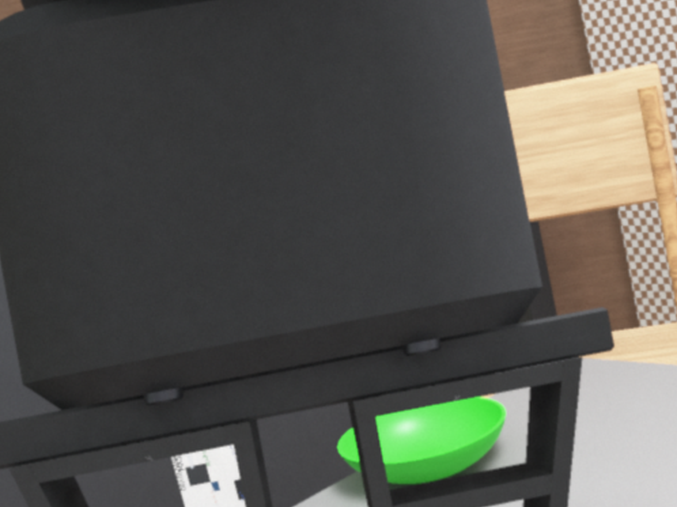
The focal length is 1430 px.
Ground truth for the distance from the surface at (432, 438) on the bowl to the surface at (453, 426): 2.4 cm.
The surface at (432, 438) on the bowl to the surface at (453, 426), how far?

2.4 cm

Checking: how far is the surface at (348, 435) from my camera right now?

141.2 cm

